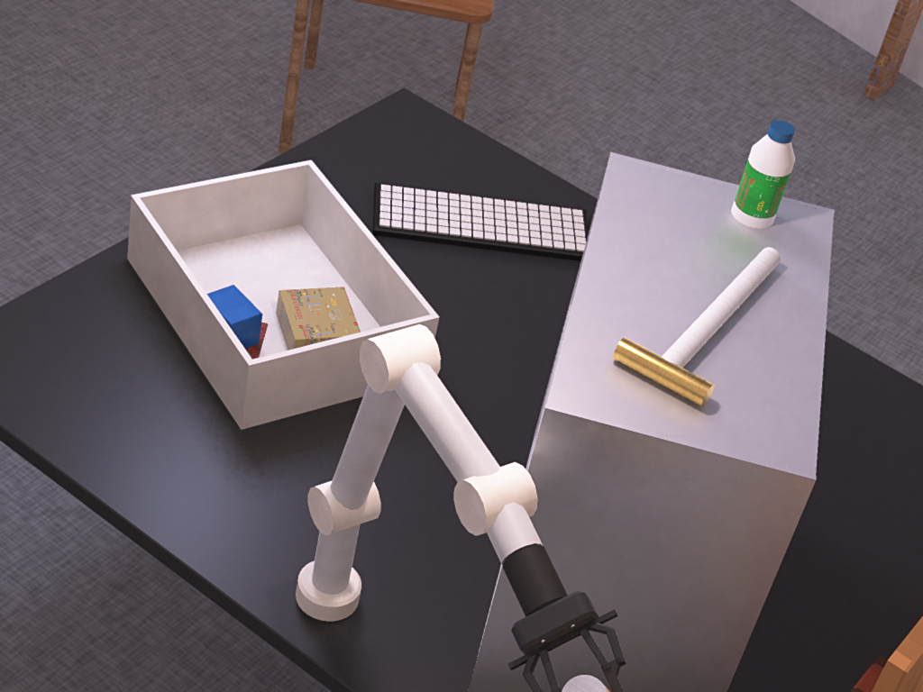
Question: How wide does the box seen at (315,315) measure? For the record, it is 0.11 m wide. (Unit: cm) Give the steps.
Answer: True size = 11.0 cm (your figure)
So the width is 11.0 cm.
